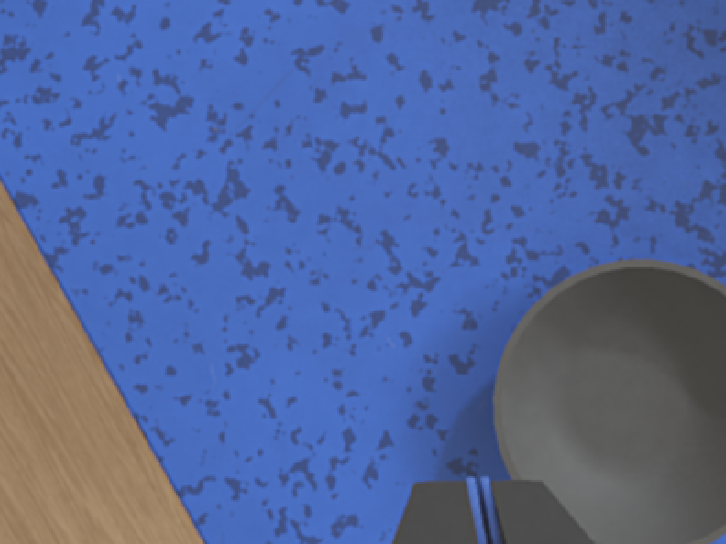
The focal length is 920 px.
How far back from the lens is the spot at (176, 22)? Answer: About 385mm
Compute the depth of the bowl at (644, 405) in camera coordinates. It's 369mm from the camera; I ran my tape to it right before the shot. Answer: 369mm
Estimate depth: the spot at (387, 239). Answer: About 379mm
